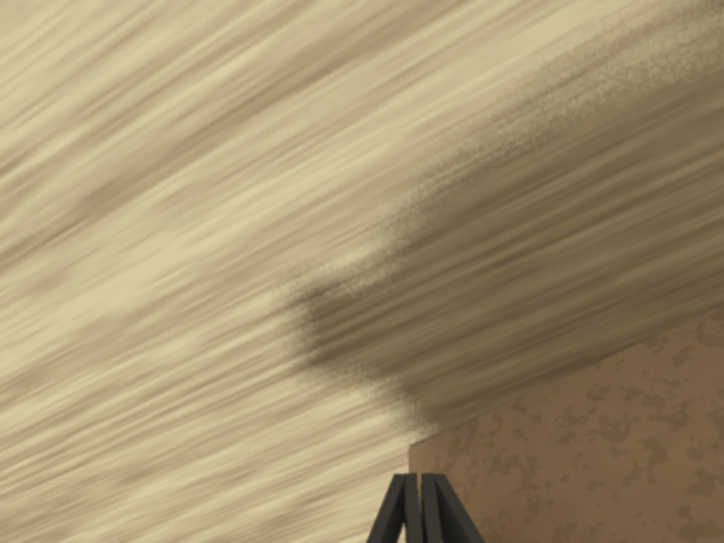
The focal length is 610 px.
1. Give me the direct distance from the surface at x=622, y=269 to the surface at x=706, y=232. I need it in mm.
15 mm.
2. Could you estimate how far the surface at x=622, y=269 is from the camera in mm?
110 mm.
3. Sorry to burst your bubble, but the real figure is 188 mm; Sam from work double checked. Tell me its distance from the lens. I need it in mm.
188 mm.
